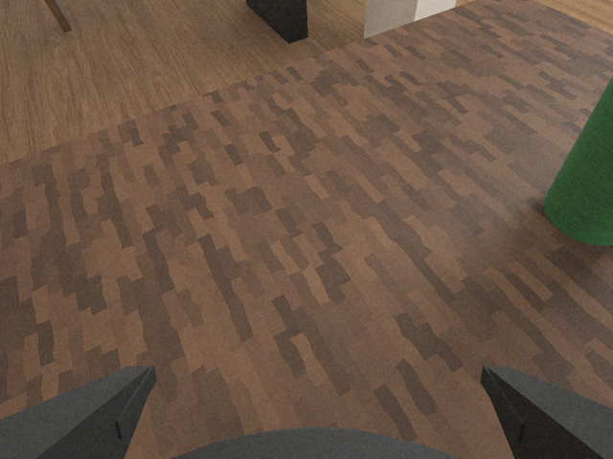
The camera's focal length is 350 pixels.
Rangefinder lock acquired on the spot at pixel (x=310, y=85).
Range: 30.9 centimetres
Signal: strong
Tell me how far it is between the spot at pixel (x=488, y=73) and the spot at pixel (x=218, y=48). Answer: 149.6 centimetres
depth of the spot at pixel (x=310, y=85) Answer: 30.9 centimetres
